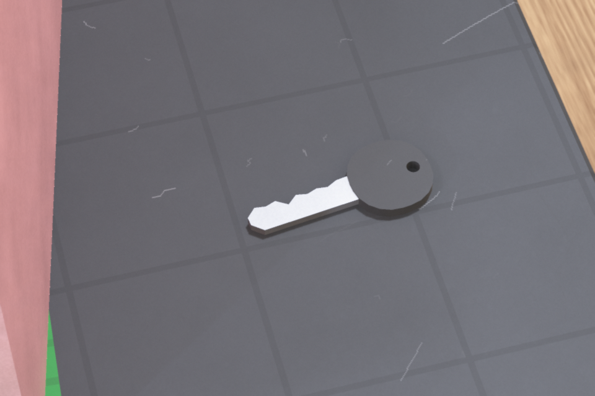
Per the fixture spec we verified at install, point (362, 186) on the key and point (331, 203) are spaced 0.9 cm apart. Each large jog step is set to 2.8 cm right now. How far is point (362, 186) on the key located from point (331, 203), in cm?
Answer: 0.9 cm
